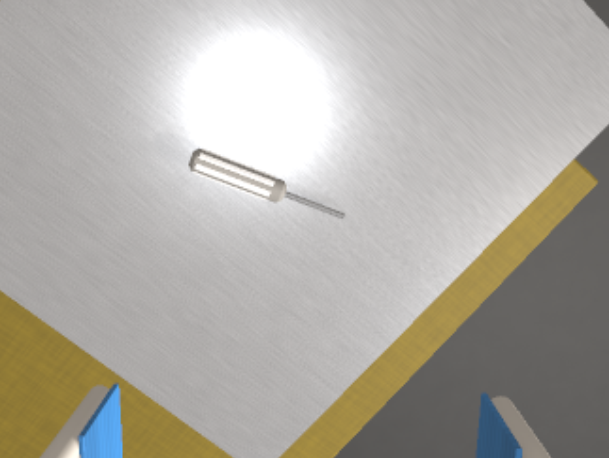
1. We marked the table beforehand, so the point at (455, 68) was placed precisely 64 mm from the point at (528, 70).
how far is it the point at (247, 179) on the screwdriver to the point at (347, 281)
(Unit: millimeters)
Measured point to point, the point at (247, 179) on the screwdriver and the point at (347, 281) are 137 millimeters apart.
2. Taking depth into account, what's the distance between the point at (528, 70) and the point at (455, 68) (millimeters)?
A straight line from the point at (528, 70) to the point at (455, 68) would be 64 millimeters long.
